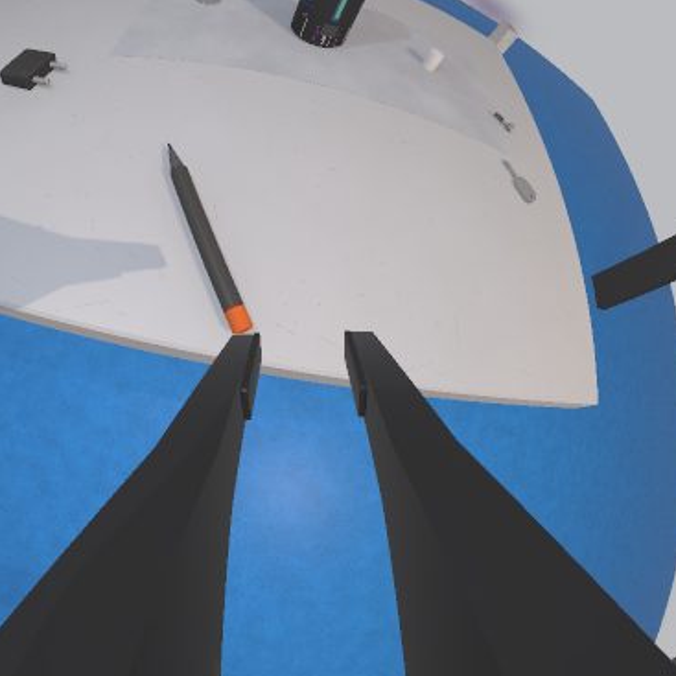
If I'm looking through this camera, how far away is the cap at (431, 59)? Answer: 0.282 m
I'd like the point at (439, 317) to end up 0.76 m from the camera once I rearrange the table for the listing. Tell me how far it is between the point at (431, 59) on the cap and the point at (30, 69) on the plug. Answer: 0.362 m
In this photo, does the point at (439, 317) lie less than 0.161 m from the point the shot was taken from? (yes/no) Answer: no
